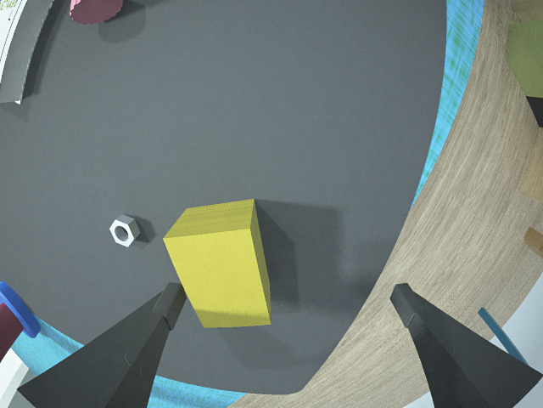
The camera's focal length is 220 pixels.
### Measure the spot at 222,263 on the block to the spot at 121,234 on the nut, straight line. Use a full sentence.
The direct distance between the spot at 222,263 on the block and the spot at 121,234 on the nut works out to 2.4 inches.

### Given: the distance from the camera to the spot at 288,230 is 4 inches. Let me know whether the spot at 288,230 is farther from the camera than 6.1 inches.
No.

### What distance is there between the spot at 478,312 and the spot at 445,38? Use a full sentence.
Taking depth into account, the spot at 478,312 and the spot at 445,38 are 108.3 inches apart.

